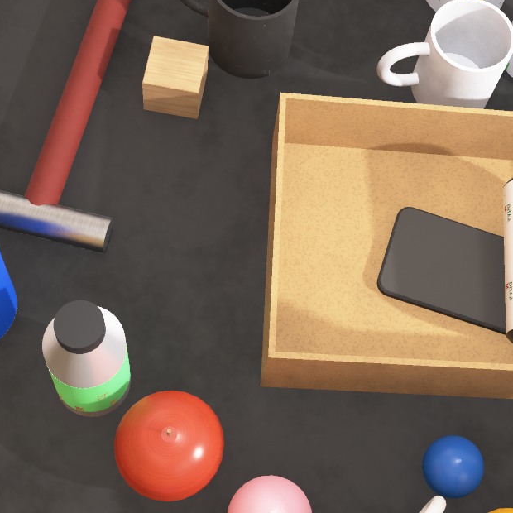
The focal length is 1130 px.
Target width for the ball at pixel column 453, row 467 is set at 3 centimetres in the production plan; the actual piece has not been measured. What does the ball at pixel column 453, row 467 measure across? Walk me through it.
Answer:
Distance ≈ 77.1 cm
Edge pixels: (431, 444), (475, 488)
Size in pixels = sqrt((475 - 431)^2 + (488 - 444)^2) = 62 px
Real size = distance * size in pixels / focal length = 77.1 * 62 / 1130 = 4.2 cm
